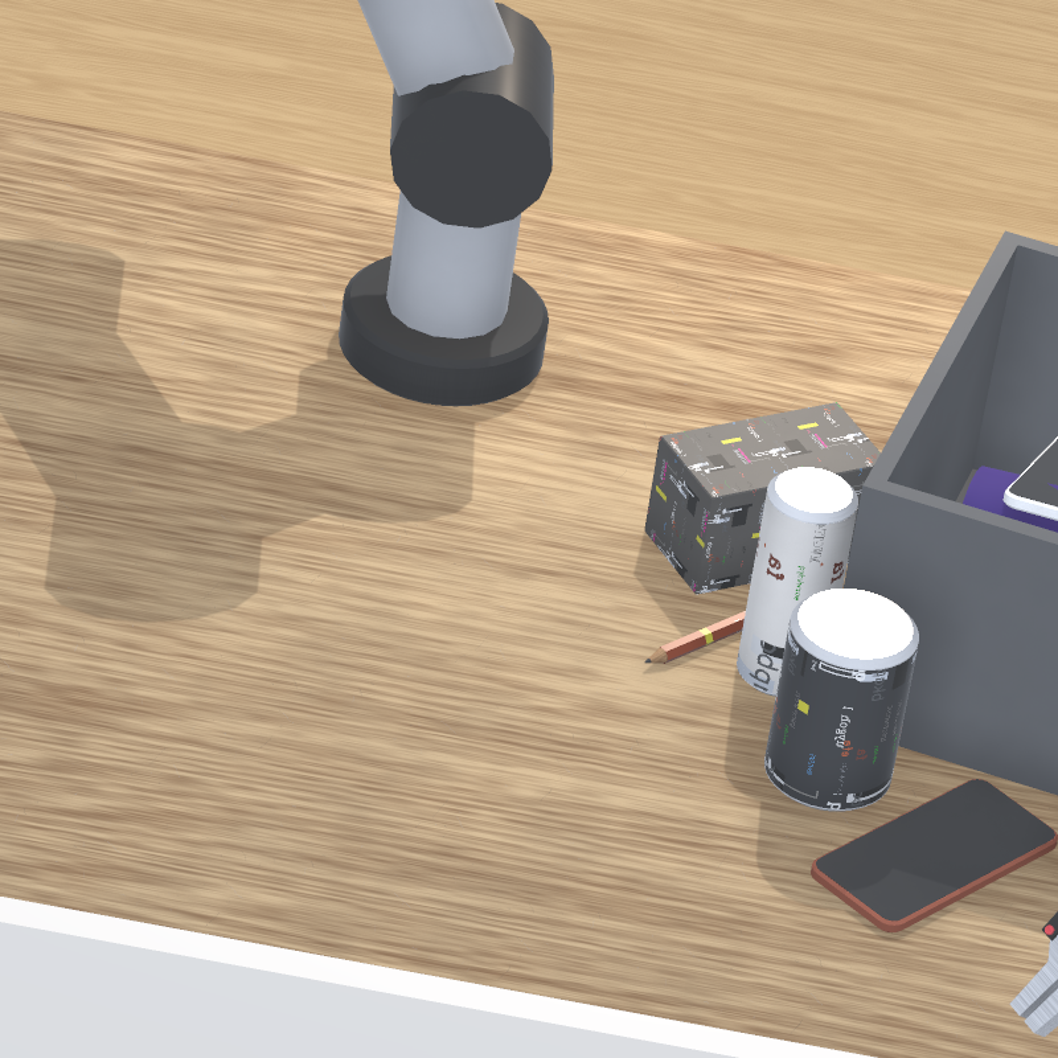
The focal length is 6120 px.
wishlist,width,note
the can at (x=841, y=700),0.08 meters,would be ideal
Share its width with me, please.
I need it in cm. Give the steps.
Distance ≈ 346.9 cm
Edge pixels: (777, 687), (903, 712)
Span in the image = √((903 − 777)² + (712 − 687)²) = 128 px
Real span = distance × span in the image / focal length = 346.9 × 128 / 6120 = 7.3 cm
